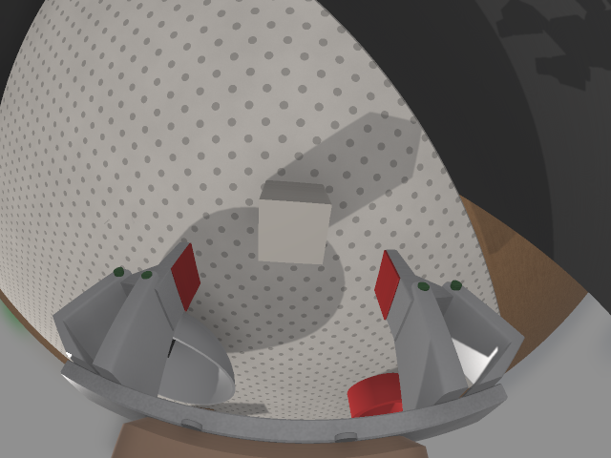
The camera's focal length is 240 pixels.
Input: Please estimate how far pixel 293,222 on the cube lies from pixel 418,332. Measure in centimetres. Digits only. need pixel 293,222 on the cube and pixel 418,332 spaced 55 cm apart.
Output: 9.4
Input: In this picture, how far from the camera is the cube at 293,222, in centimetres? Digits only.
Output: 14.1
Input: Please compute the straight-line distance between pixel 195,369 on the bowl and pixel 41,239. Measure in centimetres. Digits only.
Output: 26.4
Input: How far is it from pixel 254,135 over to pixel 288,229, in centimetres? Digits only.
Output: 7
